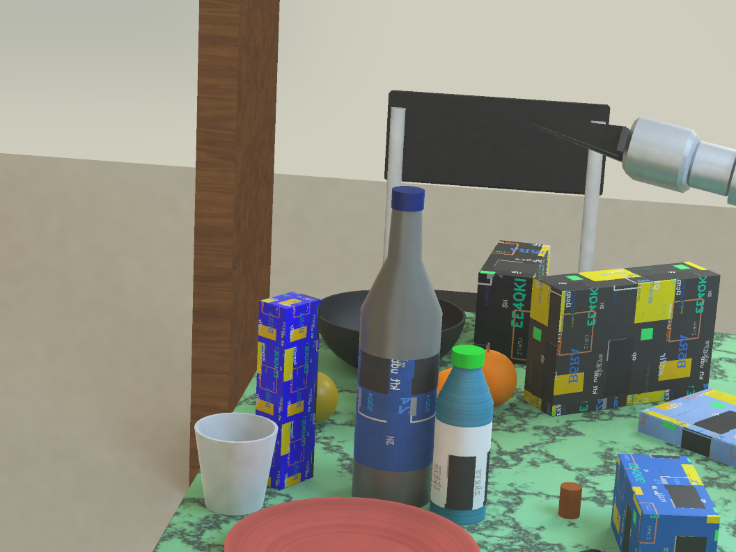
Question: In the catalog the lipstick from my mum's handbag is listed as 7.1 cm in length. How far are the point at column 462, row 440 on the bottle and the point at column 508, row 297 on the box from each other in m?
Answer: 0.49

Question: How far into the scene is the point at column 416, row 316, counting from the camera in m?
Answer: 1.56

